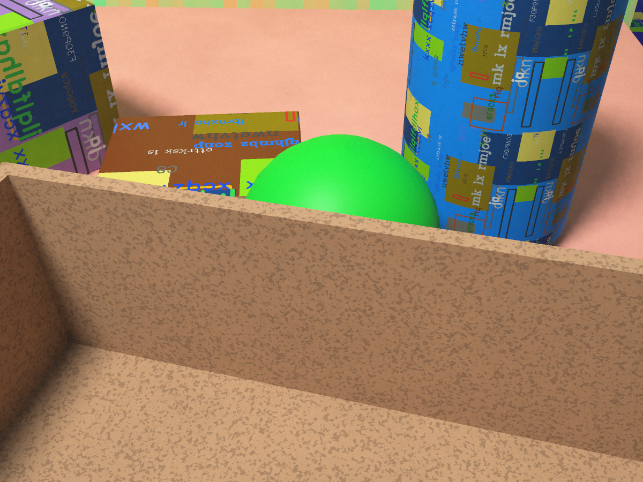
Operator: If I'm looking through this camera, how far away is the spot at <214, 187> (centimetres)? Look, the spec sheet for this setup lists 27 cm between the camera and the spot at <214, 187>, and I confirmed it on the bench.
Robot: 27 cm
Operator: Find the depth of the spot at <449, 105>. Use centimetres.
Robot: 23.5 cm
